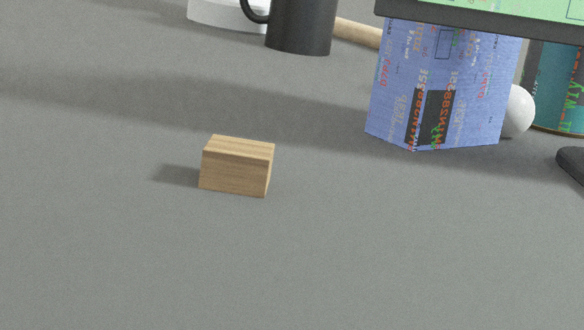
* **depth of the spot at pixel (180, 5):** 43.5 inches
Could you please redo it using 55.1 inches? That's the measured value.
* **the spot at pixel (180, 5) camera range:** 55.1 inches
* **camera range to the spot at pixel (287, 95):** 30.2 inches
